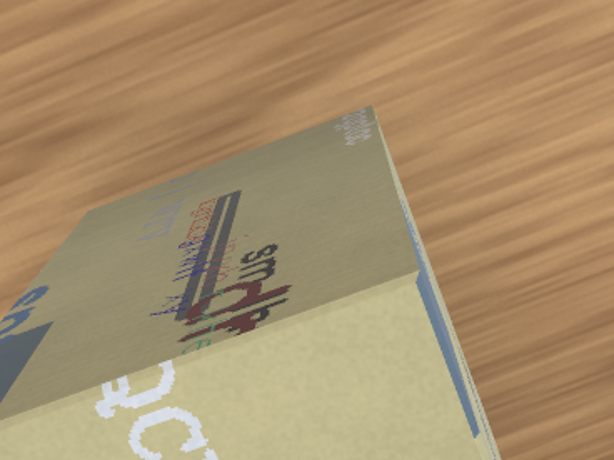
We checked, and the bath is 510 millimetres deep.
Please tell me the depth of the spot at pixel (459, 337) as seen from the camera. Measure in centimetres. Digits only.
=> 19.7
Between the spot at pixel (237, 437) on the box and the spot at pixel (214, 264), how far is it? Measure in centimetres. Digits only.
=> 3
